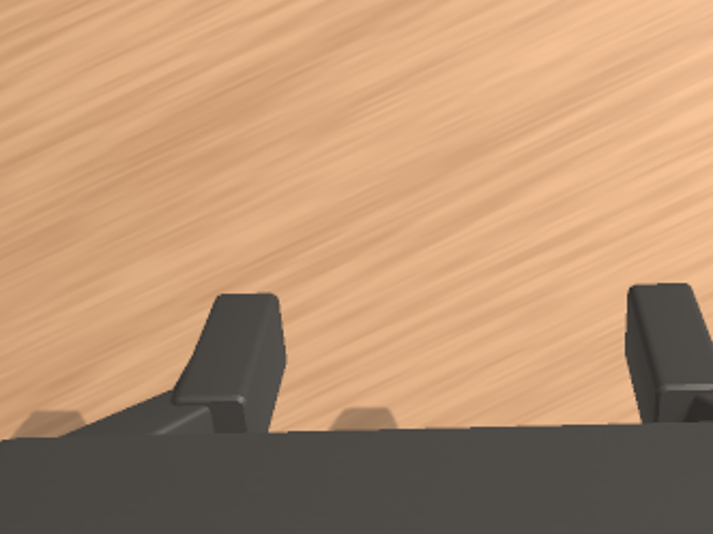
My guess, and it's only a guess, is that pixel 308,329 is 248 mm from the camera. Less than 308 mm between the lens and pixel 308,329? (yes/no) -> yes
